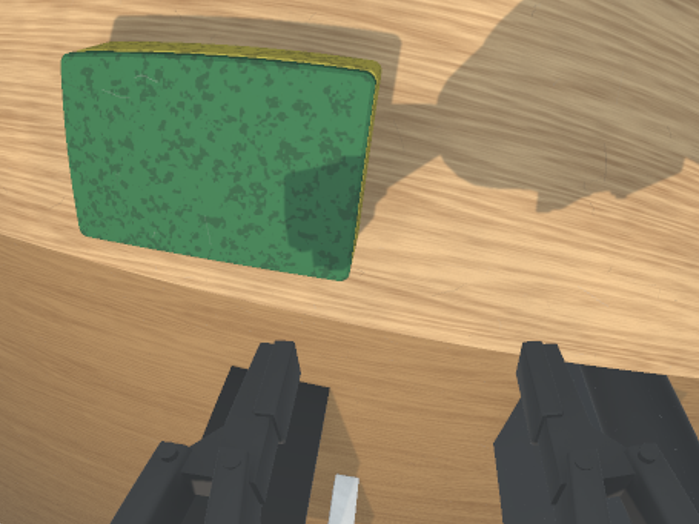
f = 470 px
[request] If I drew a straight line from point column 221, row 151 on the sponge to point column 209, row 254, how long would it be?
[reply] Approx. 3.8 centimetres
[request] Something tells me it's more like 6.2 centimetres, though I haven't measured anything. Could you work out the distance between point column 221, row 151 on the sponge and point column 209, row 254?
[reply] Approx. 3.8 centimetres
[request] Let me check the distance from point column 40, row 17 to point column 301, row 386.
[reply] Approx. 122.3 centimetres
